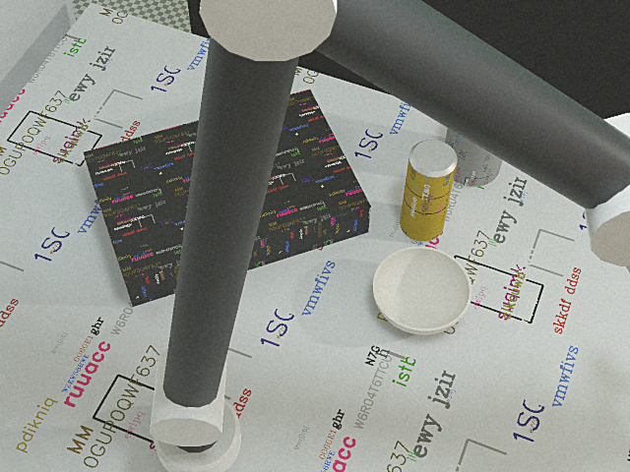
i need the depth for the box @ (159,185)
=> 114.4 centimetres
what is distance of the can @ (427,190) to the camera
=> 108.1 centimetres
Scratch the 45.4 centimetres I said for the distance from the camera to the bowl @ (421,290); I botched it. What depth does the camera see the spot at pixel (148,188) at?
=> 114.1 centimetres
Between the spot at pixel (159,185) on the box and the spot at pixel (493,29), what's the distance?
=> 64.5 centimetres
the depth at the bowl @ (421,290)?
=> 112.6 centimetres
